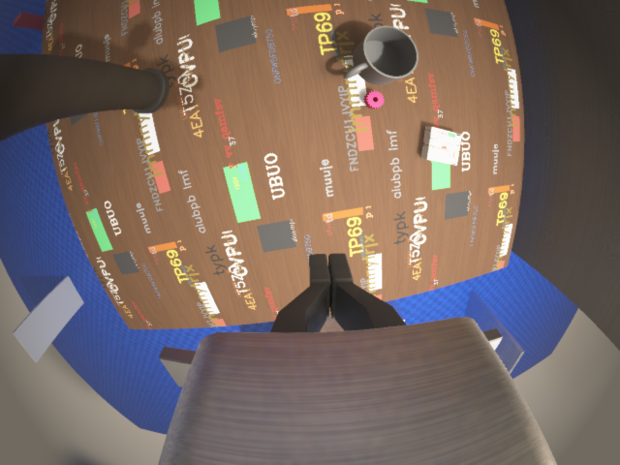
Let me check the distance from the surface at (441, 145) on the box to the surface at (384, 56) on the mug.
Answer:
19.6 cm.
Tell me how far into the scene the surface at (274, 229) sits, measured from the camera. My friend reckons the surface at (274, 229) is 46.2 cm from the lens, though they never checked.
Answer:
47.9 cm.
